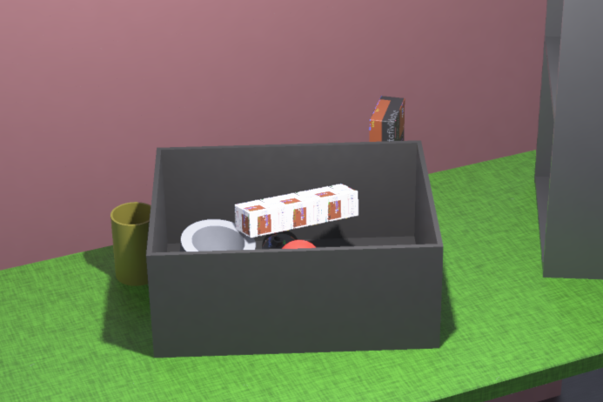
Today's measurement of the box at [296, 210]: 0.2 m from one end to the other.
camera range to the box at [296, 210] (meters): 2.4
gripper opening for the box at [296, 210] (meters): 0.06
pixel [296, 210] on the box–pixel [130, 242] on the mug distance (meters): 0.28
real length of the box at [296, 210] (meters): 0.2
